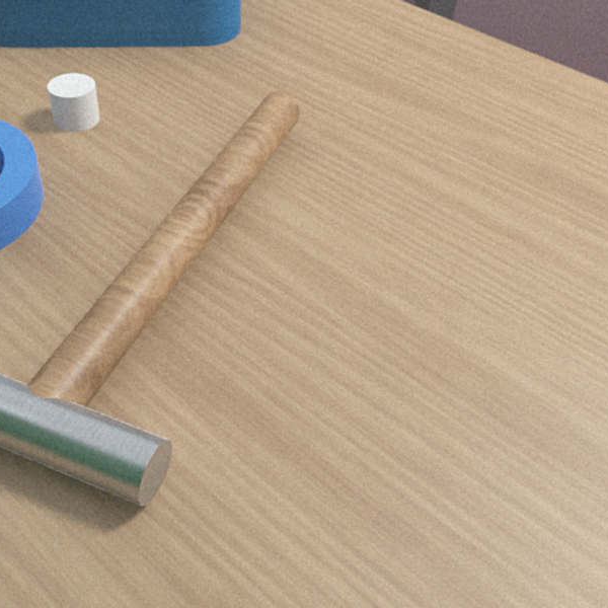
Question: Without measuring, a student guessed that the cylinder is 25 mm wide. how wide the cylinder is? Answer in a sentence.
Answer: I'd say 27 mm.

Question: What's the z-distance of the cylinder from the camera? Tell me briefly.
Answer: Around 465 mm.

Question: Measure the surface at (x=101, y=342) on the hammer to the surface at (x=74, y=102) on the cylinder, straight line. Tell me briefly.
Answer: Close to 200 mm.

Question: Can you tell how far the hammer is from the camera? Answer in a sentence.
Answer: The camera is 327 mm from the hammer.

